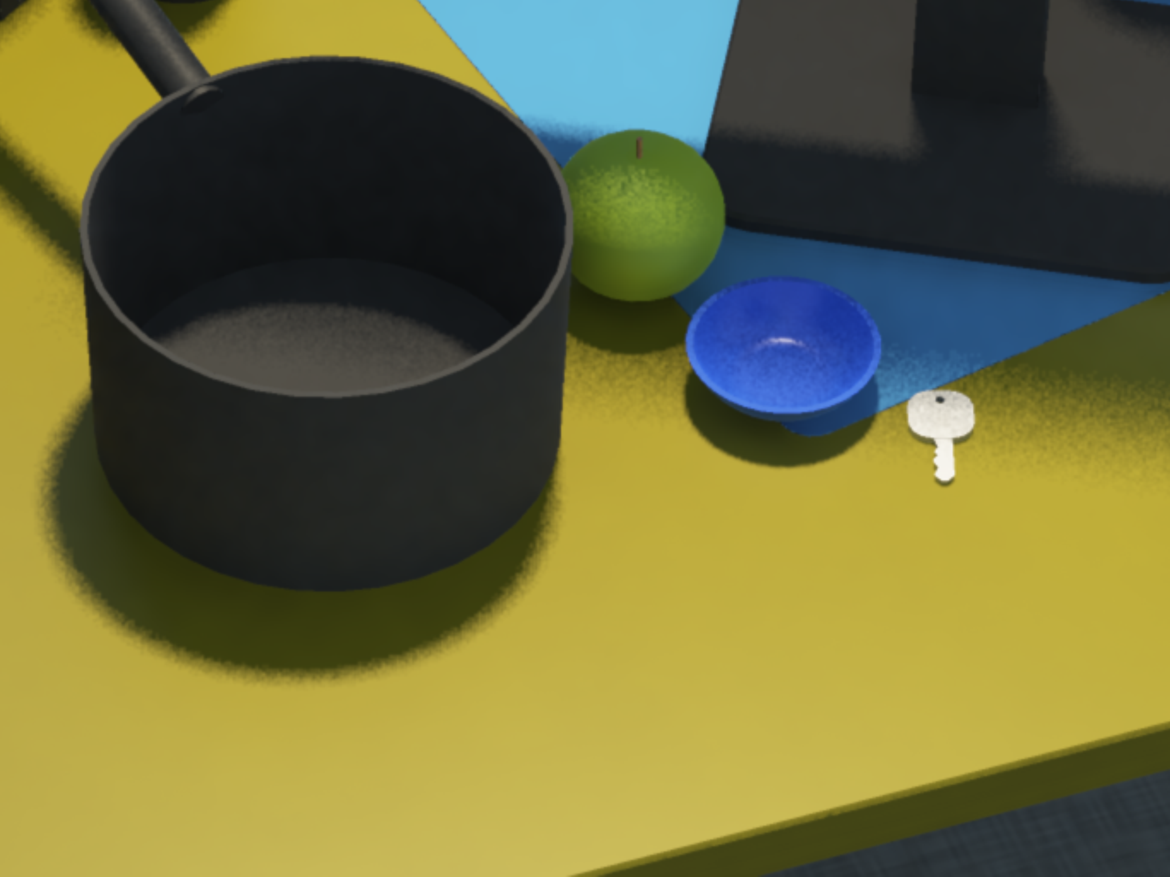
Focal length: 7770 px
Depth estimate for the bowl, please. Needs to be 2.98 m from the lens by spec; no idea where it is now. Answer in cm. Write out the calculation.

True size ≈ 8.1 cm
Opposite edges: (686, 348), (880, 348)
Size in the image = 880 − 686 = 194 px
Depth = focal length × true size / size in the image = 7770 × 8.1 / 194 = 324.4 cm
